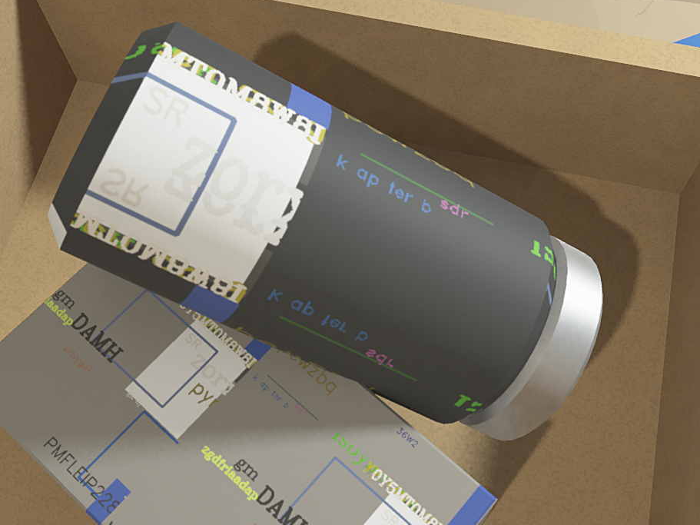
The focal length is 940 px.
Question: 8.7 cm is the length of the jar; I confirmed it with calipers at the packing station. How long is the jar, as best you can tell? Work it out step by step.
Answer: Actual size = 8.7 cm (as stated)
Answer: 8.7 cm
